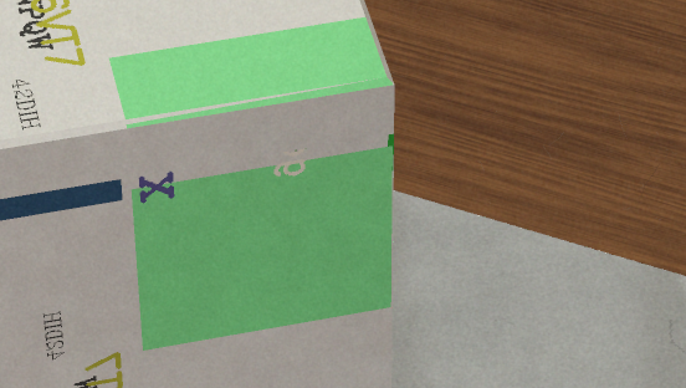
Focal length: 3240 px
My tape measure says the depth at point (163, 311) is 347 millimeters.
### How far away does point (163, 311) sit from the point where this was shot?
347 millimeters.

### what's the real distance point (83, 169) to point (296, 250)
28 millimeters.

